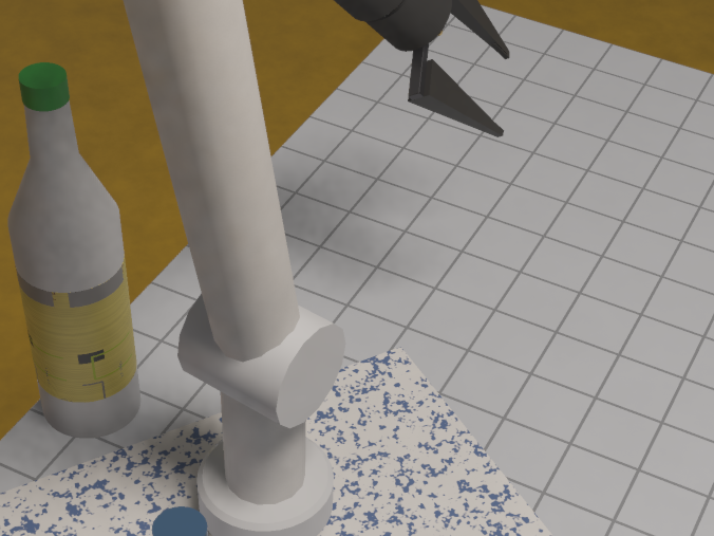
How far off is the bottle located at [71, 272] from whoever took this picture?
95.7 cm
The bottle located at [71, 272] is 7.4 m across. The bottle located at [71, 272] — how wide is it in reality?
I think there's been a mix-up: it looks like 7.4 cm, not 7.4 m.
